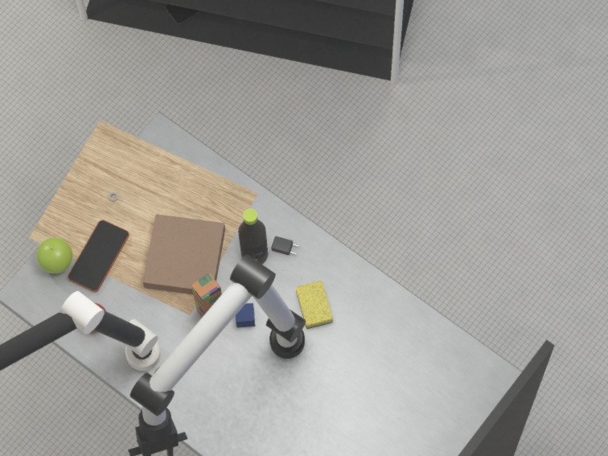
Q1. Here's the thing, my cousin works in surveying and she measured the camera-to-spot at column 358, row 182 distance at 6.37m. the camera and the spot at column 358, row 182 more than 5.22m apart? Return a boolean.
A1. true

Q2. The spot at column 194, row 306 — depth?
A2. about 5.17m

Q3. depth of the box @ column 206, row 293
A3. about 4.95m

